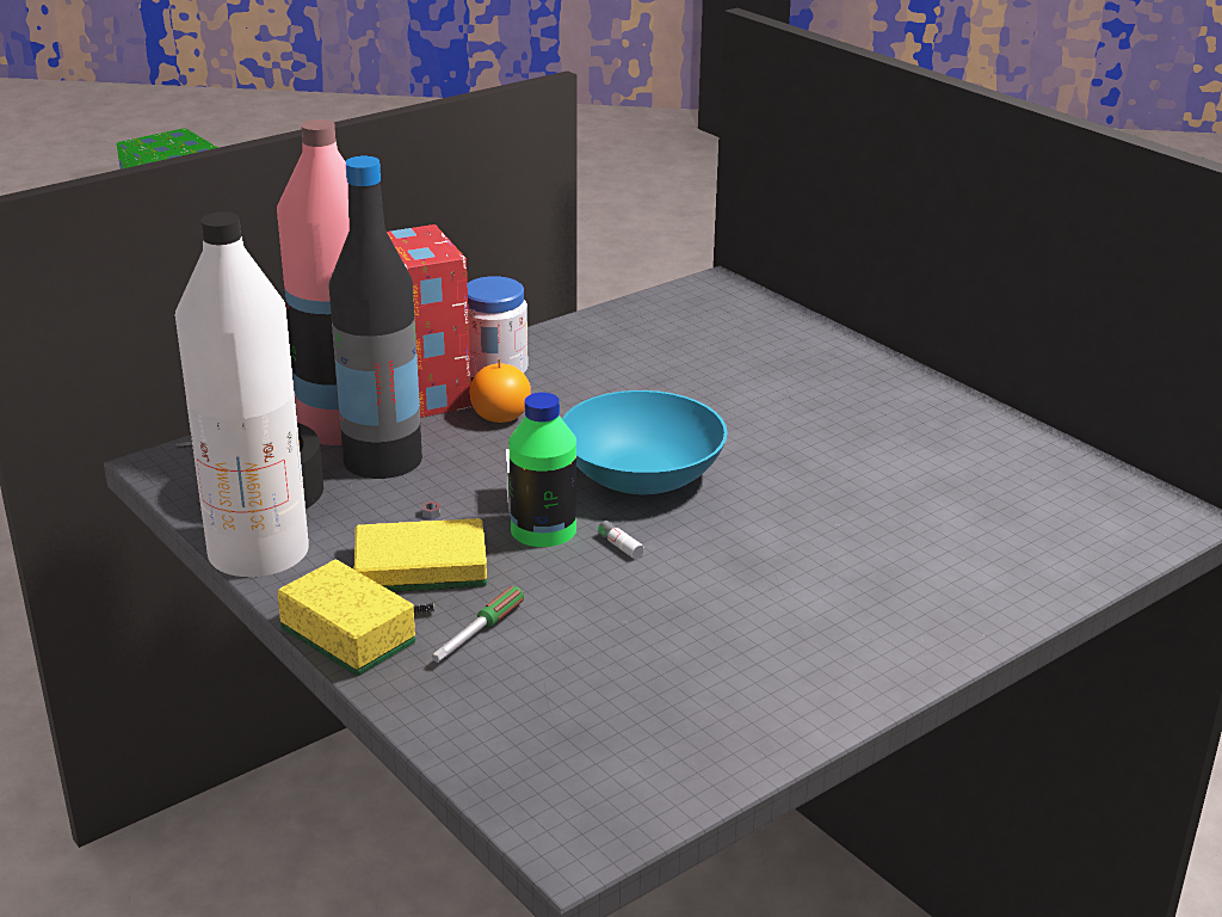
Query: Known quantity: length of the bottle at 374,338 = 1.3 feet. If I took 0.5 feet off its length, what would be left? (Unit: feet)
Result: That would be 0.8 feet.
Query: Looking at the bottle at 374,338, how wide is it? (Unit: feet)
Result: 0.3 feet wide.
